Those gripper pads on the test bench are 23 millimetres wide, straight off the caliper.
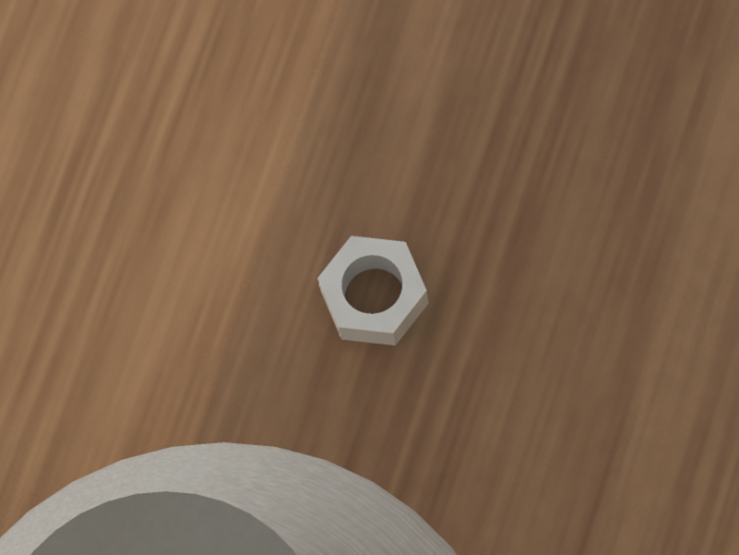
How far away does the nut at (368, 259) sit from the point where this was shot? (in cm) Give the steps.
Physical size ≈ 1.3 cm
Endpoints: (328, 309), (417, 271)
Apparent size = √((417 - 328)² + (309 - 271)²) = 97 px
Focal length ≈ 3610 px
Distance from the camera = focal length × physical size / apparent size = 3610 × 1.3 / 97 = 48.4 cm
